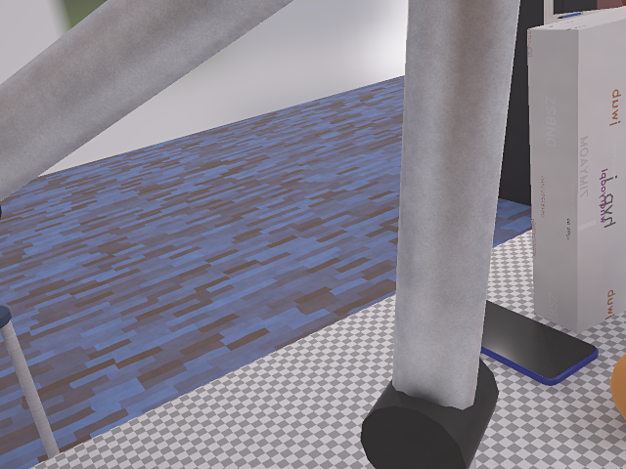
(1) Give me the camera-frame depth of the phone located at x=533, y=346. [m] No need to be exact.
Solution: 0.62 m
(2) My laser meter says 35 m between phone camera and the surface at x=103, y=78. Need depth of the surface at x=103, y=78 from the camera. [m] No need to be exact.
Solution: About 0.31 m, going by the photo. Is 35 m a typo?
